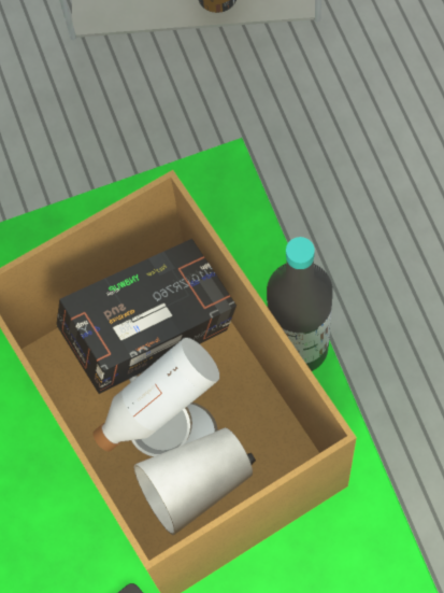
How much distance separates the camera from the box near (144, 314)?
~147 centimeters
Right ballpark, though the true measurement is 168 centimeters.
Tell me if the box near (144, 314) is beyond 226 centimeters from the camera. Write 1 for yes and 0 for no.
0
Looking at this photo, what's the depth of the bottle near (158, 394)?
~161 centimeters
